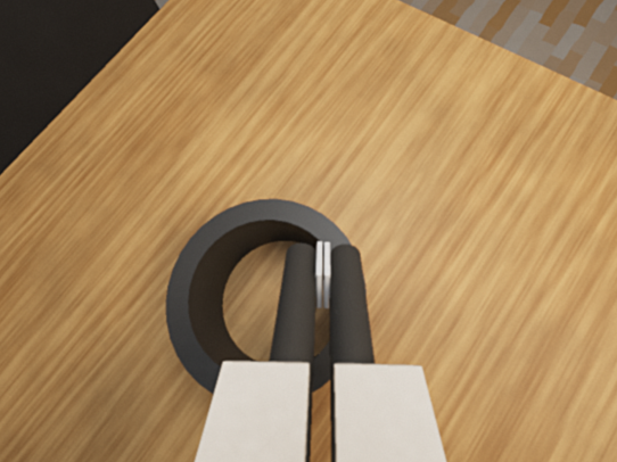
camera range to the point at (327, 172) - 23 centimetres.
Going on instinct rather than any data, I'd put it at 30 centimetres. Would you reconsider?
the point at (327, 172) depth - 23 centimetres.
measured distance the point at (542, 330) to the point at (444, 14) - 119 centimetres.
